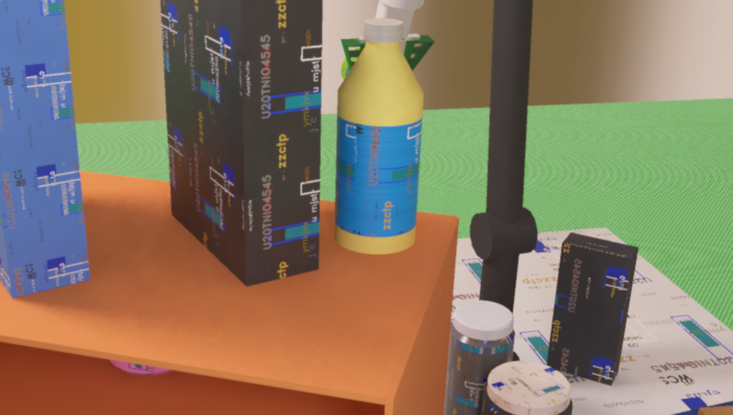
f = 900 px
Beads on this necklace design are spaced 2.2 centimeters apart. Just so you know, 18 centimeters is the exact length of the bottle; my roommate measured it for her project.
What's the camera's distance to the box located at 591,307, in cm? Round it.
101 centimeters
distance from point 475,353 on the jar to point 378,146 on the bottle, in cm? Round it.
31 centimeters
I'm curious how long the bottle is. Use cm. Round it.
18 centimeters
